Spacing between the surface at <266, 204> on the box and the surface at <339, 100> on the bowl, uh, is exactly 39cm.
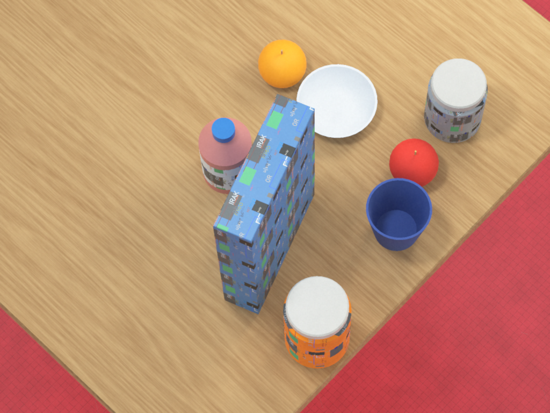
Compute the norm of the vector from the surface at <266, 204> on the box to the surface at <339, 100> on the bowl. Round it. 39cm.
